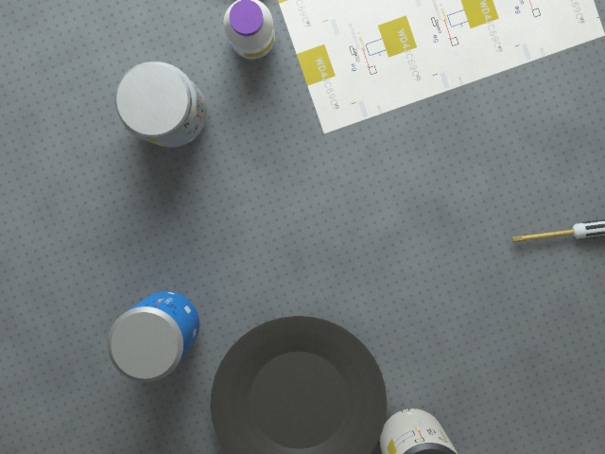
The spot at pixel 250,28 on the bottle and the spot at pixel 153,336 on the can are 28.3 centimeters apart.
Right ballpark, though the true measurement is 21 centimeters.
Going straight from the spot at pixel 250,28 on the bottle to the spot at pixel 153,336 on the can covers 21 centimeters.
